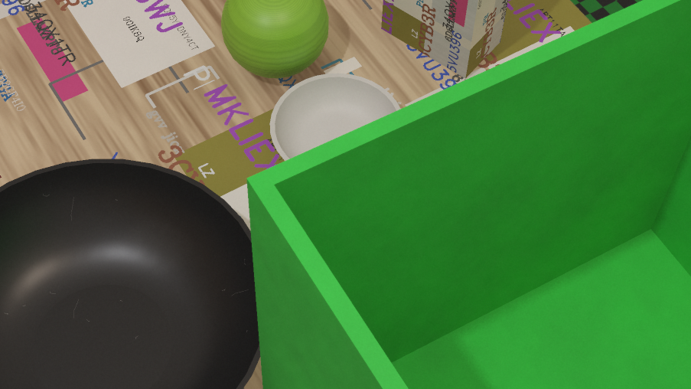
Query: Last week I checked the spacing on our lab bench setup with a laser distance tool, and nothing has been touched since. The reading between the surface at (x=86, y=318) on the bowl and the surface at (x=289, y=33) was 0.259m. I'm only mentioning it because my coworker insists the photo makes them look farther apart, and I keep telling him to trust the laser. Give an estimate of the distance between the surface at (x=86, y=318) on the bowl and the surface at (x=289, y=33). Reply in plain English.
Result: Straight-line distance, the surface at (x=86, y=318) on the bowl to the surface at (x=289, y=33): 0.259m.
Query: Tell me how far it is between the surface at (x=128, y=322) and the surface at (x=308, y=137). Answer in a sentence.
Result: Between the surface at (x=128, y=322) and the surface at (x=308, y=137), the distance is 0.202m.
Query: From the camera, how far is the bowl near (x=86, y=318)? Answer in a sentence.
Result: The bowl near (x=86, y=318) is at a depth of 0.85m.
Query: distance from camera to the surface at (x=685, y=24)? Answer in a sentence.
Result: Measured from the camera, the surface at (x=685, y=24) is 0.688m away.
